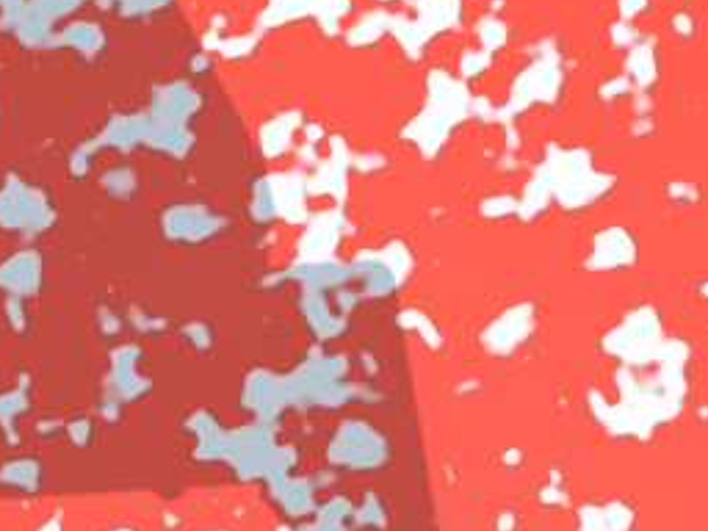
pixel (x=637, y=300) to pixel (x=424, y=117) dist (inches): 1.7
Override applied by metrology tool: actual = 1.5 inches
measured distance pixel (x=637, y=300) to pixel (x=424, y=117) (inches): 1.5
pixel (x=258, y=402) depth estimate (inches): 5.2
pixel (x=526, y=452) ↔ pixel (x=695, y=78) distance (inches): 2.2
